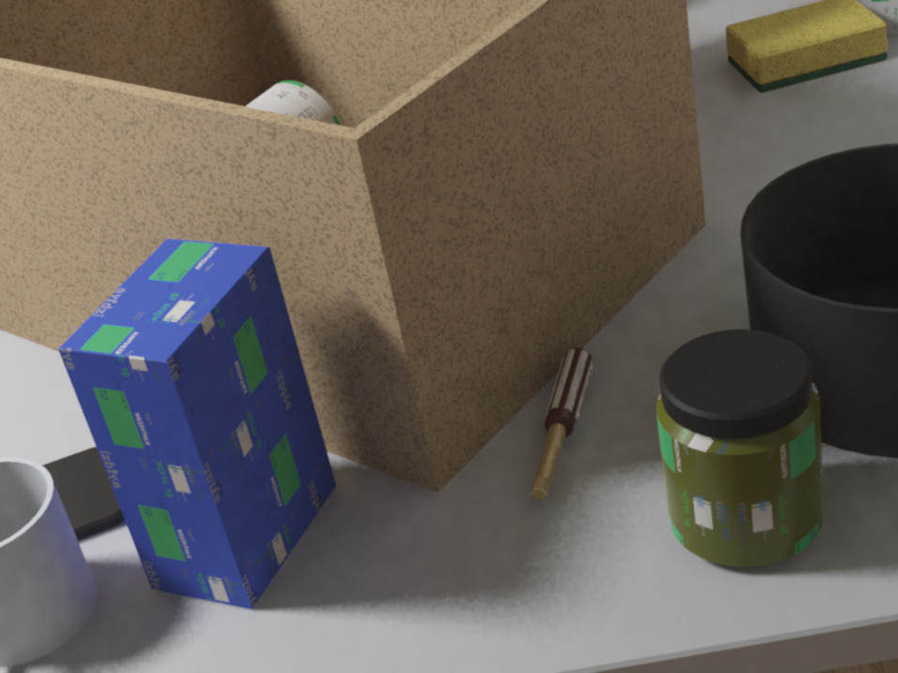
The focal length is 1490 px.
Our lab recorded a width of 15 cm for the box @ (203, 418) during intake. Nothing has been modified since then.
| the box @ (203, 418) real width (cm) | 15 |
